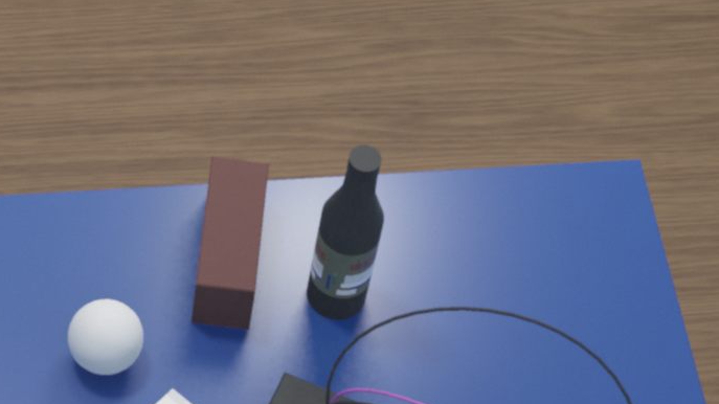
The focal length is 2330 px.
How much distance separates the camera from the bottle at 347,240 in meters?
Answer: About 2.18 m
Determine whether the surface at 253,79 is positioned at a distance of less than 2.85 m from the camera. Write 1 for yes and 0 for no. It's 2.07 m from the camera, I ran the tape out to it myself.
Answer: 1
